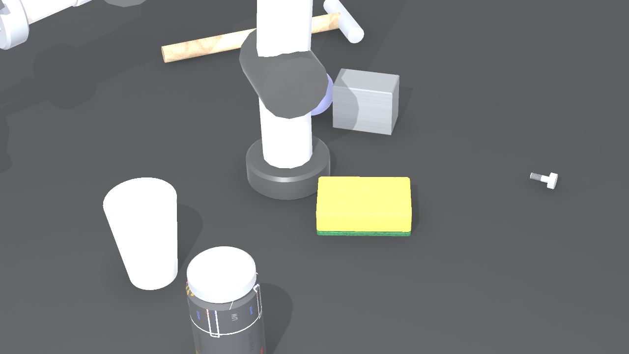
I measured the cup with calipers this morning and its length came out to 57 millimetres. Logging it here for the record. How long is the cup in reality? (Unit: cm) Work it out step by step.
Real size ≈ 5.7 cm (as stated)
There's nothing to calculate: the length is 5.7 cm.
